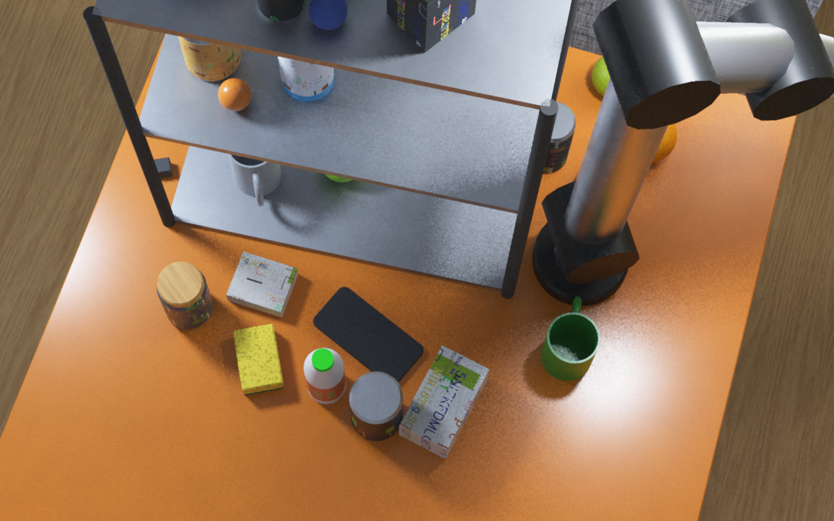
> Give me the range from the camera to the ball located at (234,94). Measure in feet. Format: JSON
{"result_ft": 6.5}
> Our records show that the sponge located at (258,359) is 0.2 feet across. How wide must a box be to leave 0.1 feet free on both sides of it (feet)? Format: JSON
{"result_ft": 0.4}
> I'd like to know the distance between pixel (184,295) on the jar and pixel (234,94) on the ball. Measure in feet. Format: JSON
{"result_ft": 1.1}
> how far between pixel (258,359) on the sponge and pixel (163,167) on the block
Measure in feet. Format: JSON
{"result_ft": 1.2}
